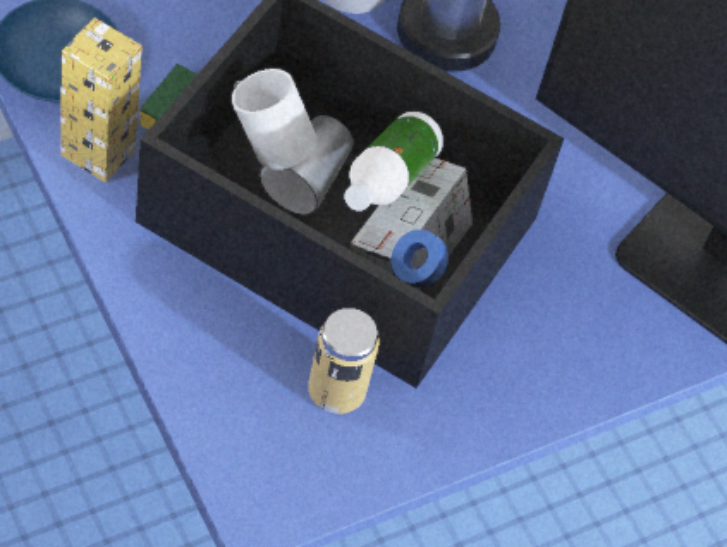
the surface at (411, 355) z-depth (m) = 2.4
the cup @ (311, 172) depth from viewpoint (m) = 2.5
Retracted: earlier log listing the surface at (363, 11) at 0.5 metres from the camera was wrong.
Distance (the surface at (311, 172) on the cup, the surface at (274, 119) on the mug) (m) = 0.1
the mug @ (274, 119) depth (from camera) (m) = 2.4
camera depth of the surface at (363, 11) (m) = 2.7
